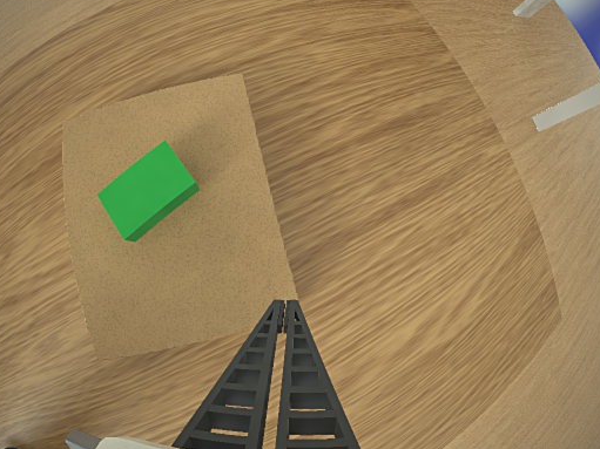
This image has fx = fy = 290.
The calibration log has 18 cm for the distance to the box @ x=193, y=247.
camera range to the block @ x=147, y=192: 16 cm
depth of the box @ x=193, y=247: 18 cm
